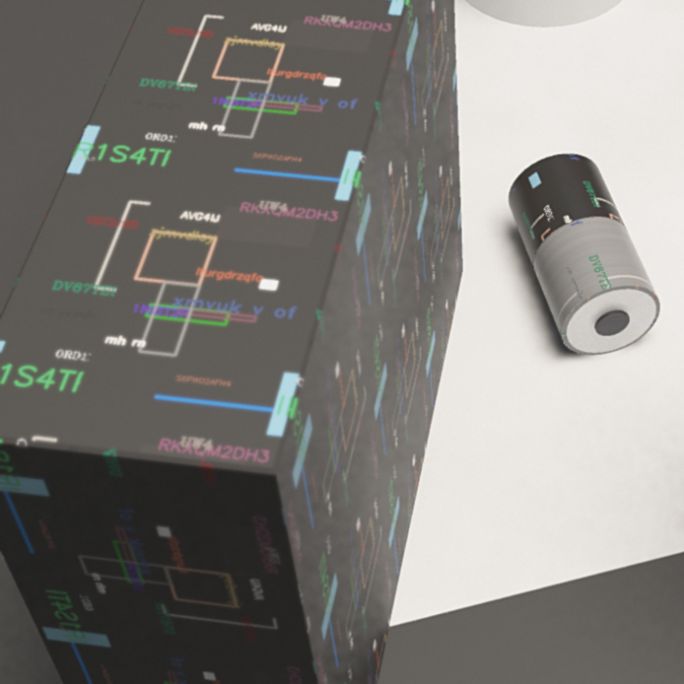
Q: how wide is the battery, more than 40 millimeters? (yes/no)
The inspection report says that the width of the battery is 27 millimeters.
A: no
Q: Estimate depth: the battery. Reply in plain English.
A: The camera is separated from the battery by 416 millimeters.
